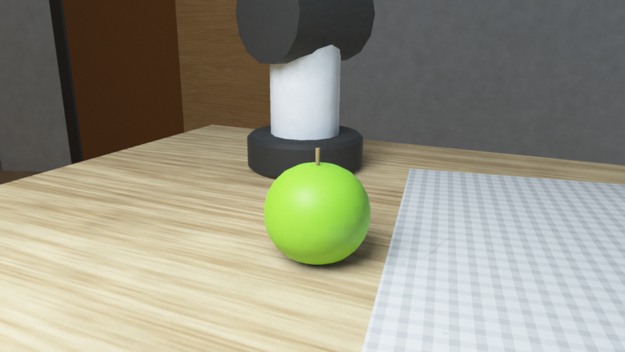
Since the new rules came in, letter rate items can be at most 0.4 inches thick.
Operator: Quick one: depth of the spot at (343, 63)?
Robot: 101.1 inches.
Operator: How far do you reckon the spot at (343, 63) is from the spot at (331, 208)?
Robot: 94.1 inches.
